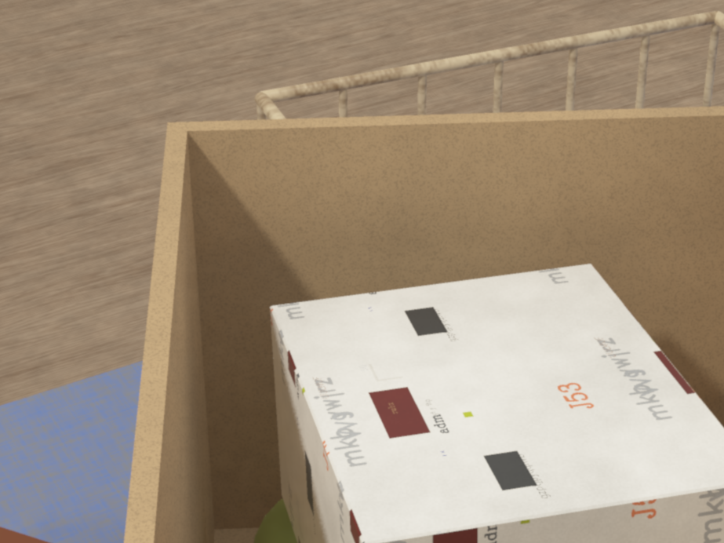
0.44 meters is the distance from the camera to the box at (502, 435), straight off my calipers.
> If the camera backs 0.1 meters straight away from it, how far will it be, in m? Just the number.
0.54
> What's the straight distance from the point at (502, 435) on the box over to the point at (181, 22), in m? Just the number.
2.194
